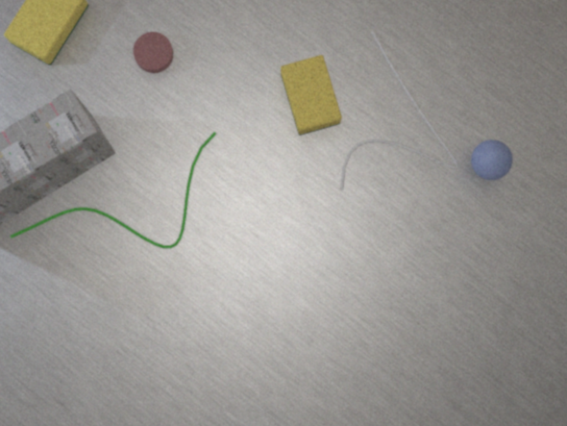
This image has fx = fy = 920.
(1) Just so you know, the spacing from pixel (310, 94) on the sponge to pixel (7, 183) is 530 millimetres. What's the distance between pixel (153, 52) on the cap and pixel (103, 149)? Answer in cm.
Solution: 20.3 centimetres
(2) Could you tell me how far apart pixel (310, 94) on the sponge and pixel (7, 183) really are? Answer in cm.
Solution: 53 centimetres
